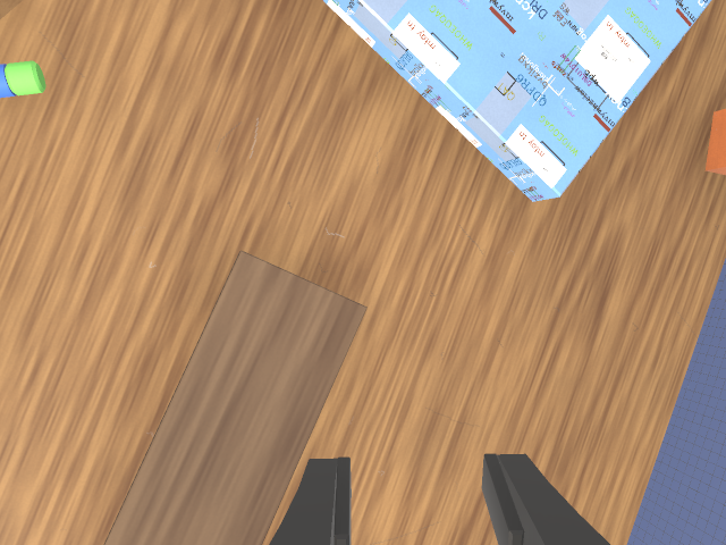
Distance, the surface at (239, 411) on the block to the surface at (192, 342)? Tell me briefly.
approx 47 millimetres

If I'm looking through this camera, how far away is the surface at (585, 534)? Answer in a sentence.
Its depth is about 82 millimetres.

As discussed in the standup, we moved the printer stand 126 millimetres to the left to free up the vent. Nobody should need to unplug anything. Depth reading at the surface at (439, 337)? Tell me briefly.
Close to 226 millimetres.

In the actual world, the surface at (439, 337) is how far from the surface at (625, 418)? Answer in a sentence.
I'd say 95 millimetres.

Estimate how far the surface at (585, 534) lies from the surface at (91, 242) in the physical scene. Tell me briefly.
Looks like 177 millimetres.

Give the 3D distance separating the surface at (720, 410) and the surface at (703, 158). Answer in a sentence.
My estimate is 318 millimetres.

